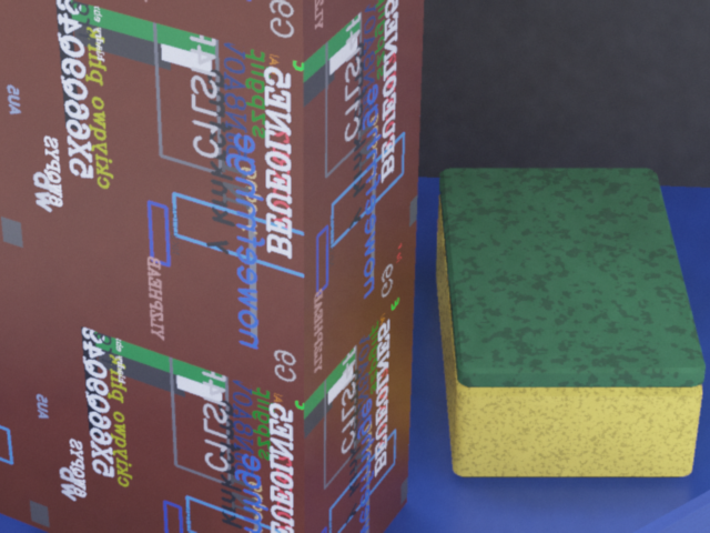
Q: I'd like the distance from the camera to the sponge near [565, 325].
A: 20.7 inches
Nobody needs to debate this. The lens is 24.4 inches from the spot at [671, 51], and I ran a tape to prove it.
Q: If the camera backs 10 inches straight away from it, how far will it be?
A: 34.4 inches
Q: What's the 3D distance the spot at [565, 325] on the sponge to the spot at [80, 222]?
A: 5.4 inches
